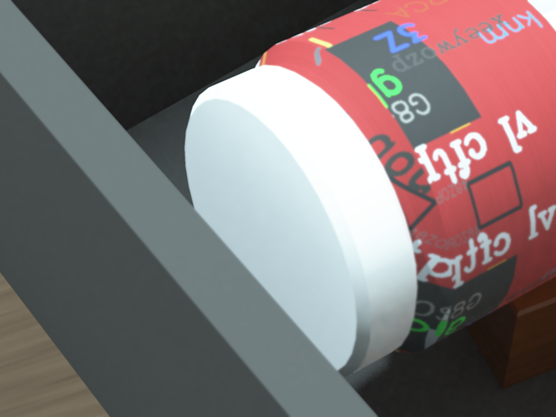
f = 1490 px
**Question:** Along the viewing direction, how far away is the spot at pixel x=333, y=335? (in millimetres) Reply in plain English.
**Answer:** The spot at pixel x=333, y=335 has a depth from the camera of 299 mm.

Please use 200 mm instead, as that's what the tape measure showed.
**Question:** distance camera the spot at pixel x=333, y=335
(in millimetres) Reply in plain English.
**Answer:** The depth of the spot at pixel x=333, y=335 is 200 mm.

